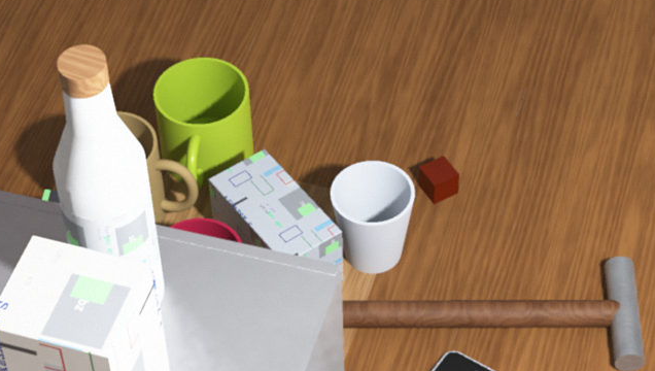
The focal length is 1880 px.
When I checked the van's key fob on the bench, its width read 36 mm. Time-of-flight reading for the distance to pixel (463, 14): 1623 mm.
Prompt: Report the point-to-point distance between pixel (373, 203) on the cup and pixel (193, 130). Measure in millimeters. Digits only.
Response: 150

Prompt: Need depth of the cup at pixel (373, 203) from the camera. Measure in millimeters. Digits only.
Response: 1449

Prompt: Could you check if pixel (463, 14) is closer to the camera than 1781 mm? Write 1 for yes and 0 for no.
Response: 1

